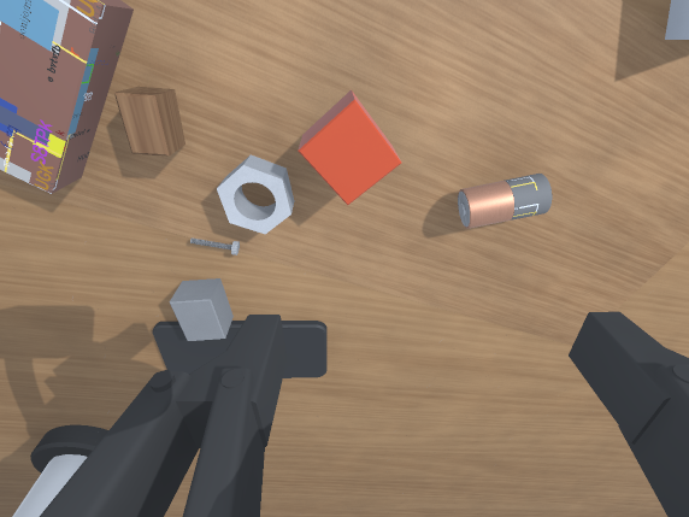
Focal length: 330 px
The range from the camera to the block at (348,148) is 168 millimetres.
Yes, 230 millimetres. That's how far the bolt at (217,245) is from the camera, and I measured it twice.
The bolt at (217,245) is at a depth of 230 millimetres.
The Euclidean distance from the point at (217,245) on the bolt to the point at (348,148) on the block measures 118 millimetres.
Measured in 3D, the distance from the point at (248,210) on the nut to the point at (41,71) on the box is 108 millimetres.
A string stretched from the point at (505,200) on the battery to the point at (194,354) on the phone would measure 269 millimetres.
